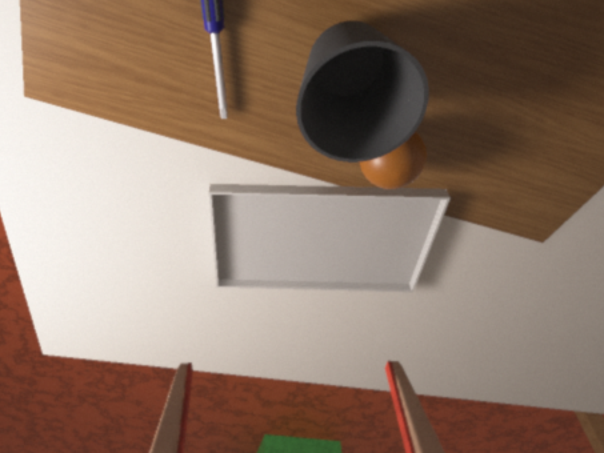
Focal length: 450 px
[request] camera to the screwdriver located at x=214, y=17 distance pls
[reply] Approximately 32.8 centimetres.
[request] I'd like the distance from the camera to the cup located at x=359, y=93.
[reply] Maybe 38.7 centimetres.
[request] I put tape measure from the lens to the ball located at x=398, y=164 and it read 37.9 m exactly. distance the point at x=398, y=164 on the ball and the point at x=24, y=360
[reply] That's roughly 223 centimetres.
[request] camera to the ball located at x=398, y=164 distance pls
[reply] That 37.9 m doesn't fit this picture. I'd estimate 37.9 centimetres.
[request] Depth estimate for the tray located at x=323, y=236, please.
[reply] Somewhere near 50.2 centimetres.
